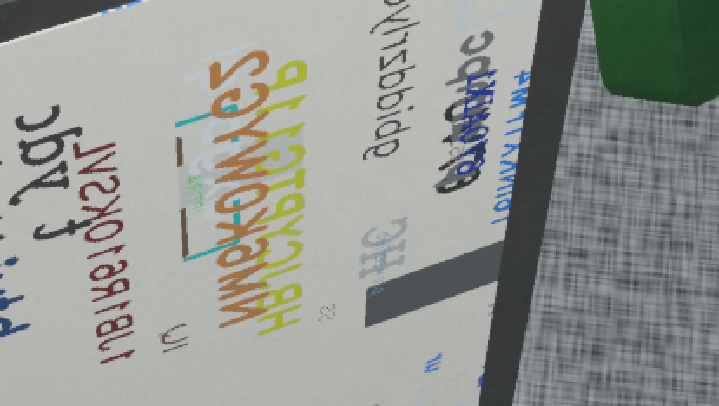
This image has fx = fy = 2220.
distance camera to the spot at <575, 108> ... 864 mm.
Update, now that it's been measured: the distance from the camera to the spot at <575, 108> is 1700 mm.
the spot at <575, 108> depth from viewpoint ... 1700 mm.
